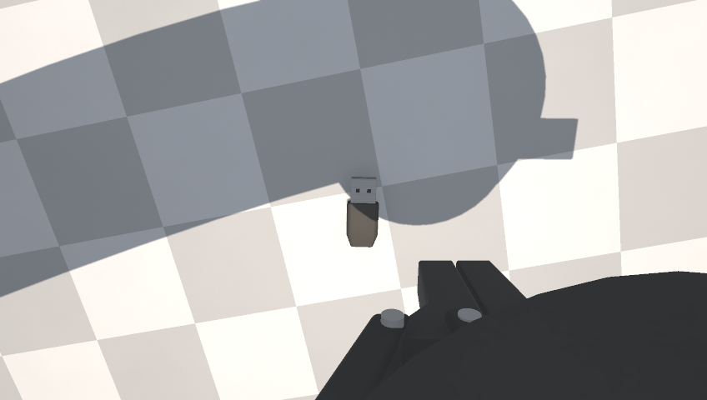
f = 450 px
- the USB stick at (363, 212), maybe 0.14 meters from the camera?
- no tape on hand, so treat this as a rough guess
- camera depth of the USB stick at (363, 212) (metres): 0.214
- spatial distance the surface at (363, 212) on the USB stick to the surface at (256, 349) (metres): 0.099
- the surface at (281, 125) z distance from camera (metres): 0.21
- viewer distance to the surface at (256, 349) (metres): 0.244
